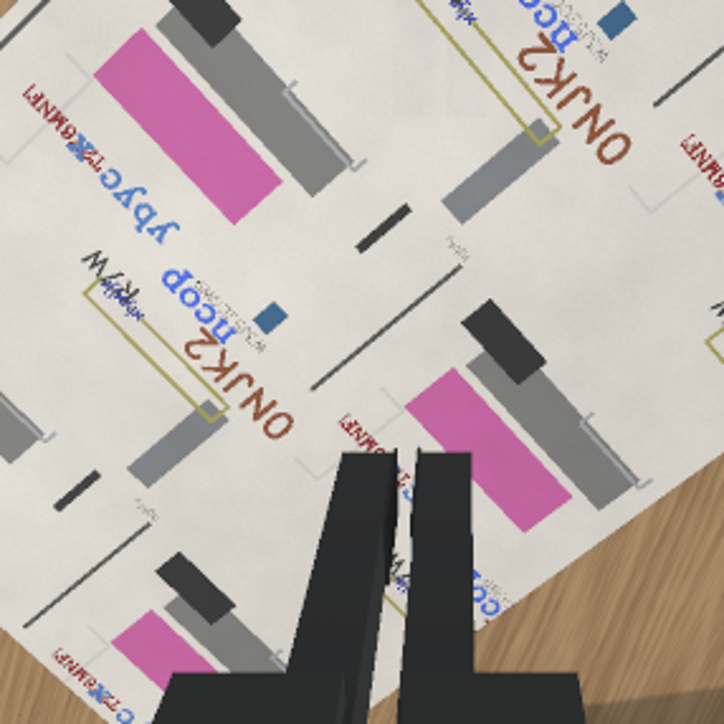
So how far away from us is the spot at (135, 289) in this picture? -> Maybe 294 millimetres.
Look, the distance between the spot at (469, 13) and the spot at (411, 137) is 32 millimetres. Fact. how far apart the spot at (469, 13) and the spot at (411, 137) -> I get 32 millimetres.
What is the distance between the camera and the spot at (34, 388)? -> 291 millimetres.
